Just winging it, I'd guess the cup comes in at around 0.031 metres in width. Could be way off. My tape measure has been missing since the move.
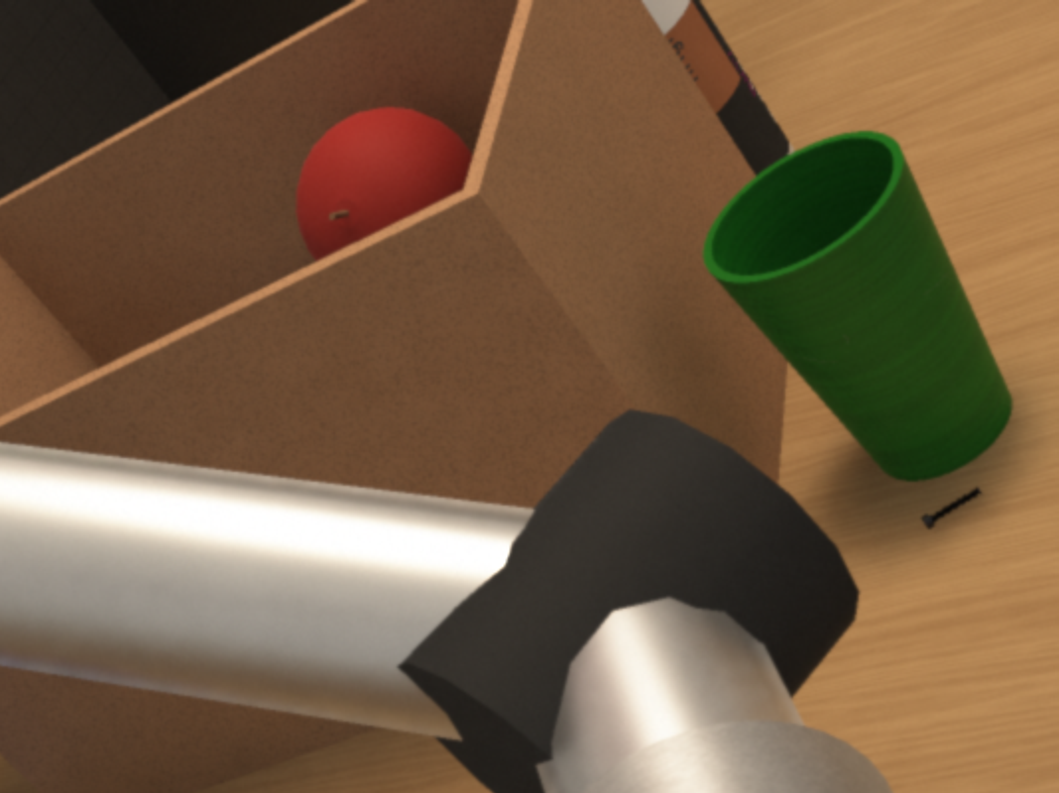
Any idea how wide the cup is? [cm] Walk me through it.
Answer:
Distance ≈ 64.4 cm
Edges: (799, 375), (944, 249)
Size in the image = sqrt((944 - 799)^2 + (375 - 249)^2) = 192 px
Focal length ≈ 2120 px
Physical size = distance * size in the image / focal length = 64.4 * 192 / 2120 = 5.8 cm
